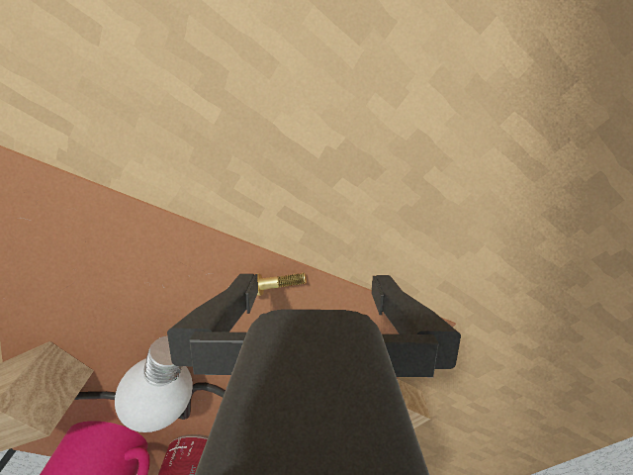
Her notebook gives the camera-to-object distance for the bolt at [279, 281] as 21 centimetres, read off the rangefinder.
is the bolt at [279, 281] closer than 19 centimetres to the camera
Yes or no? No.
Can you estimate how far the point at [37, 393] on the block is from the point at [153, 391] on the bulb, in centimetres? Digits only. 10
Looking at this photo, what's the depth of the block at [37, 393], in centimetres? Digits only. 24
